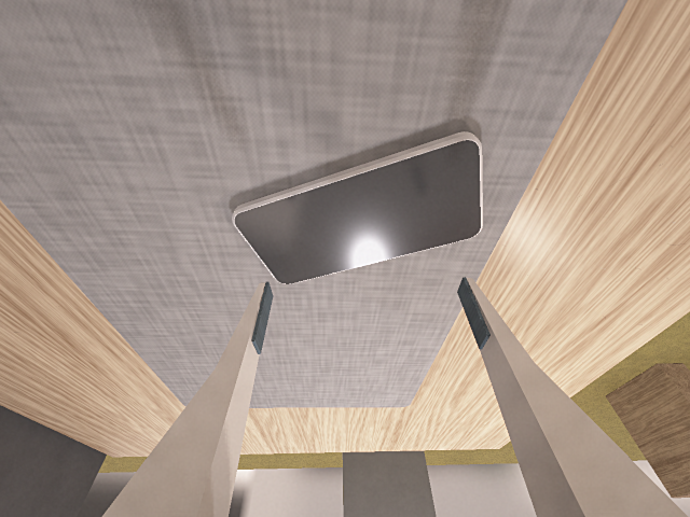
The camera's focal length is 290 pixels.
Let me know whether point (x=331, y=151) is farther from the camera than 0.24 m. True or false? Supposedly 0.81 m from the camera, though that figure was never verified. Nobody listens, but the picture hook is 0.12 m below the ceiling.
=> False.
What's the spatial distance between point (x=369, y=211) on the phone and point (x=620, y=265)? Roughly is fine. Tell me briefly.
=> 0.22 m
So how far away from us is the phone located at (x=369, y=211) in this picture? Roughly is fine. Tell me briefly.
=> The camera is 0.18 m from the phone located at (x=369, y=211).
